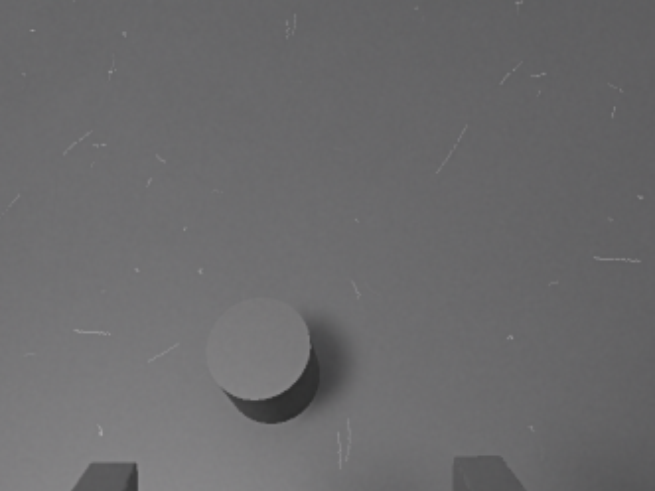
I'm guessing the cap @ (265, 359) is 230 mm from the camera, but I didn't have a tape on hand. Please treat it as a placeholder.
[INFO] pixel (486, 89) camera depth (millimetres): 257
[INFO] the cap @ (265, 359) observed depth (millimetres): 188
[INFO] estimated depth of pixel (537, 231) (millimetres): 228
